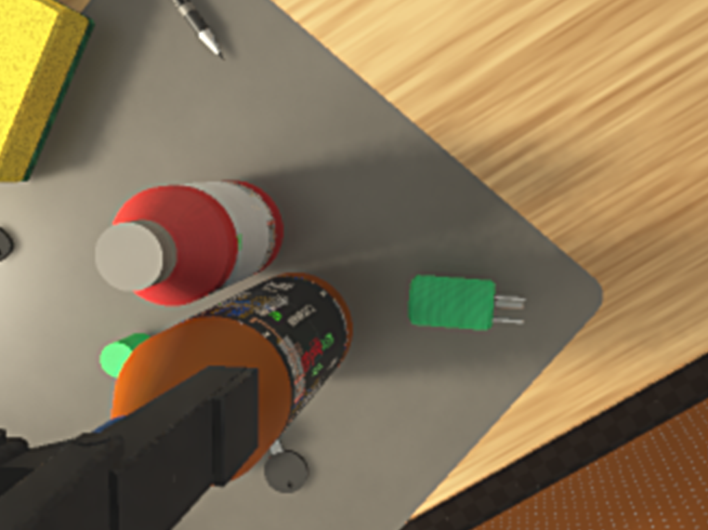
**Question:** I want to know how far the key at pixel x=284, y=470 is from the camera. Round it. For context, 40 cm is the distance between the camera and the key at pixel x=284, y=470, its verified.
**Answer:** 40 cm.

